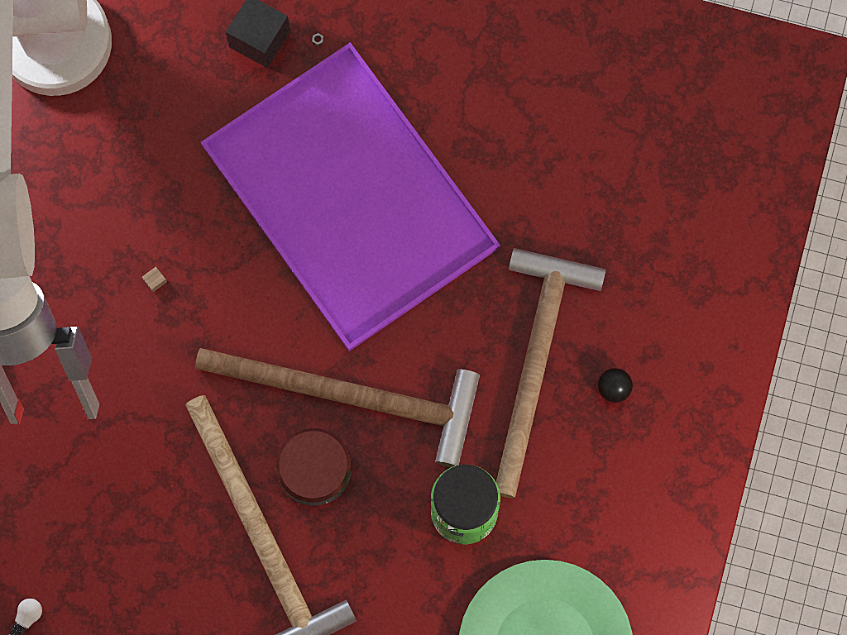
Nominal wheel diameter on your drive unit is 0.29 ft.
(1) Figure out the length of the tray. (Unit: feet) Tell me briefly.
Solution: Roughly 1 ft.
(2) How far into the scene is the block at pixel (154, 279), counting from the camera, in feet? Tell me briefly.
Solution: That's 8.7 ft.
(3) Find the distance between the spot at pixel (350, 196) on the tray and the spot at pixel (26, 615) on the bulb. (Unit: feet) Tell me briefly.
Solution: approx 2 ft
